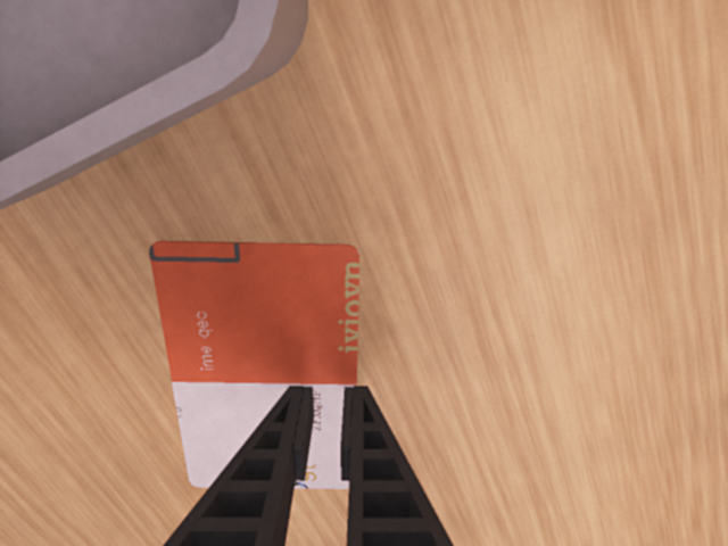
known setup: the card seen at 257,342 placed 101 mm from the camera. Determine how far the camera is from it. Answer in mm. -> 101 mm
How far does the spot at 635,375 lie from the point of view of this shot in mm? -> 106 mm
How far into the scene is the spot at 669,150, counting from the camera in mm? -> 85 mm
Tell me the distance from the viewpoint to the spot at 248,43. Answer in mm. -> 51 mm
